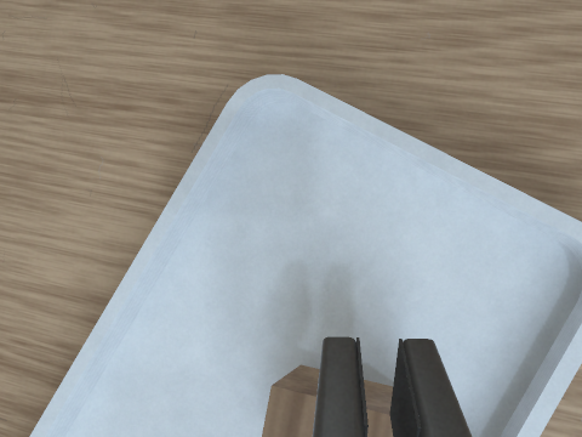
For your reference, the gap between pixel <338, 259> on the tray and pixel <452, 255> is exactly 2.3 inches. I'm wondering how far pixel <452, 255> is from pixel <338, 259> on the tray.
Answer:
2.3 inches
